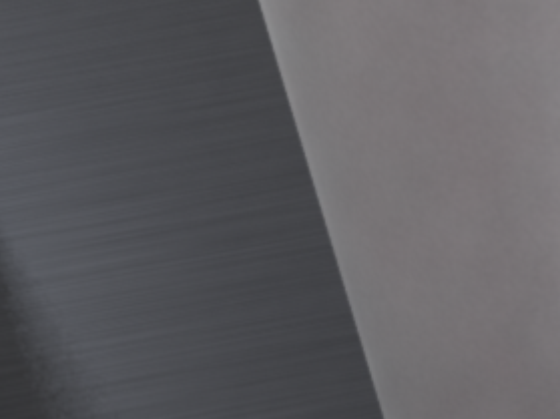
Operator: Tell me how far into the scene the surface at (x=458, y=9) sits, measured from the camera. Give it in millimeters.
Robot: 234 mm
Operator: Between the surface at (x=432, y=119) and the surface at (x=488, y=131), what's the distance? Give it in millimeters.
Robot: 6 mm
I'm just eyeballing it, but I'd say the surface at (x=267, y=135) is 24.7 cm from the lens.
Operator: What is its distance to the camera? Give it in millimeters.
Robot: 427 mm
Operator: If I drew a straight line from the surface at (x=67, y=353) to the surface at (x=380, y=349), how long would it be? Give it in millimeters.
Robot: 105 mm
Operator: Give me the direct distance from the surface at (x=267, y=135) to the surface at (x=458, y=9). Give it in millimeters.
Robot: 194 mm
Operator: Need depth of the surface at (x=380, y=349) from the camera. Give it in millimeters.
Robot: 276 mm
